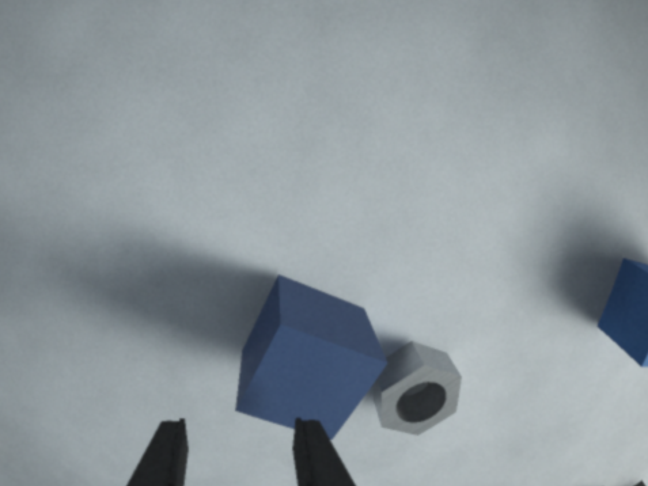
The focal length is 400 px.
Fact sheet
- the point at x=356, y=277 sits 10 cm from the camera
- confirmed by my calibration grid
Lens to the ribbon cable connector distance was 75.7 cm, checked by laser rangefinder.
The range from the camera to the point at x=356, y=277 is 10 cm.
